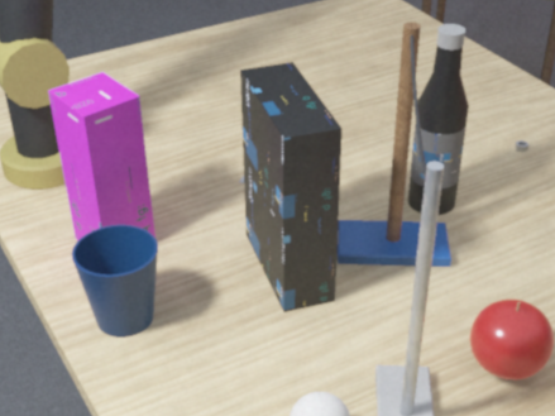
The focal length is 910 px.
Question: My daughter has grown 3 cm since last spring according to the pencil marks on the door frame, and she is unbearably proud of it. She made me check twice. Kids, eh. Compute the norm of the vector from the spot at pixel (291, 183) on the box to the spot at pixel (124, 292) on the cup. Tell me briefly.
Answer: It comes to 20 cm.

